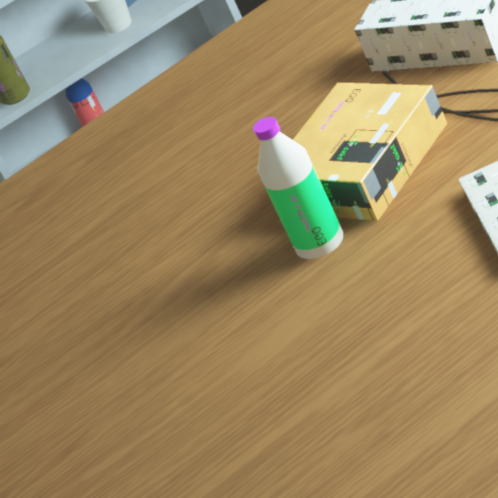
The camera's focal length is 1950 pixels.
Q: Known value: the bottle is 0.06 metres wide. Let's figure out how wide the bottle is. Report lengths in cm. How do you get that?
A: Actual size ≈ 6.0 cm (from the question)
There's nothing to calculate: the width is 6.0 cm.
